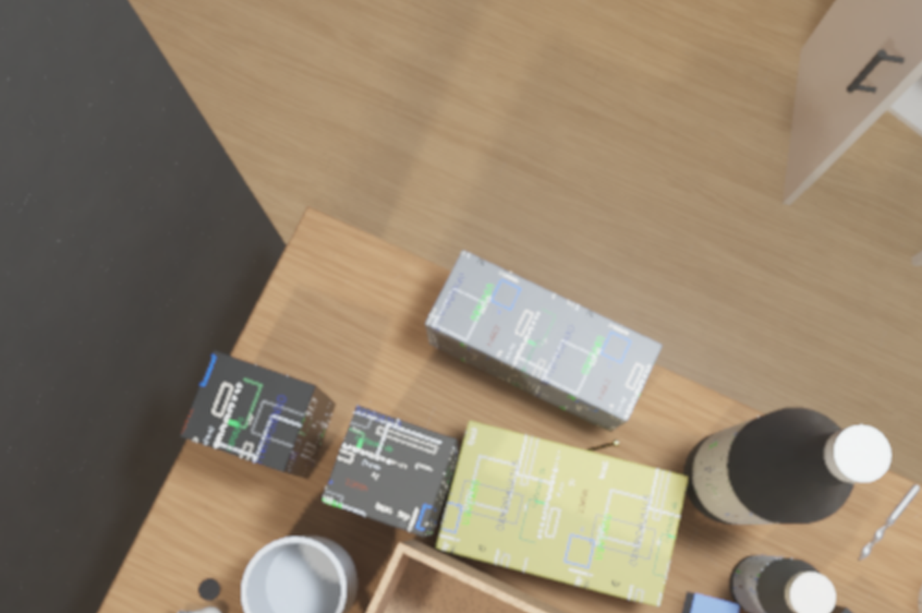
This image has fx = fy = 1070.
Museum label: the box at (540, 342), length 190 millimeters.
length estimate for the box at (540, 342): 190 millimeters
